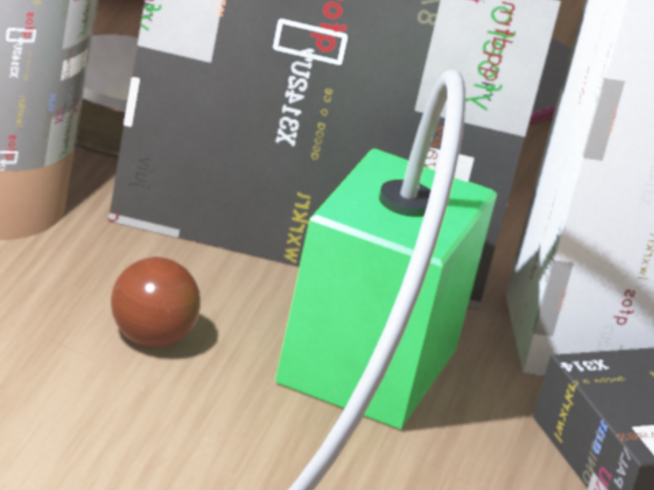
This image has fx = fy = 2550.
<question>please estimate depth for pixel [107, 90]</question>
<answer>~1.35 m</answer>
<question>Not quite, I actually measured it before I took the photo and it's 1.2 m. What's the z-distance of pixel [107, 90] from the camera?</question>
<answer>1.2 m</answer>
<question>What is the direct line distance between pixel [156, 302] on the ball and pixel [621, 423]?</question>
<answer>~0.2 m</answer>
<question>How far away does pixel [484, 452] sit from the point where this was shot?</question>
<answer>~1.05 m</answer>
